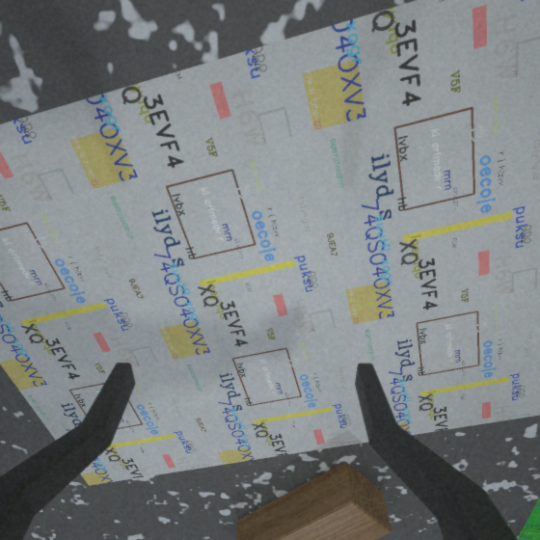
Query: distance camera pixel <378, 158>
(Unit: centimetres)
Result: 16
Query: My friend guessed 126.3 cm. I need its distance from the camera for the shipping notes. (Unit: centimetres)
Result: 16
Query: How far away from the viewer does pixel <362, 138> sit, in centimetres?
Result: 15.6
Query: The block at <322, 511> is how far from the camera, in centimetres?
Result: 23
